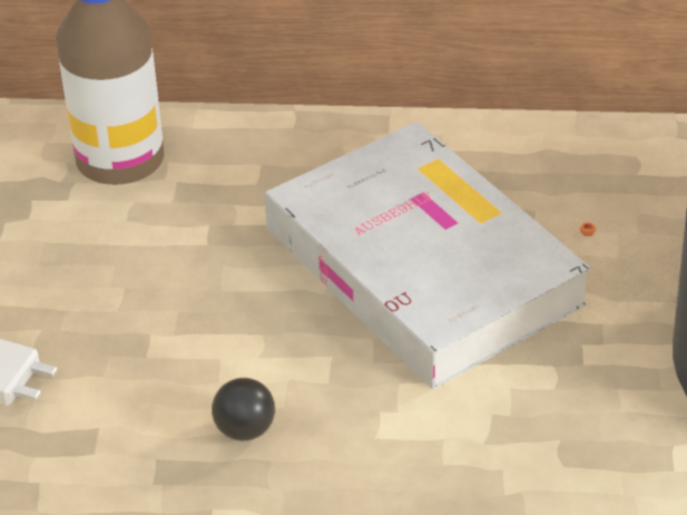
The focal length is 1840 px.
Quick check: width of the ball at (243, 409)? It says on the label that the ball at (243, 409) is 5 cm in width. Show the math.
True span ≈ 5.0 cm, as given
So the width is 5.0 cm.
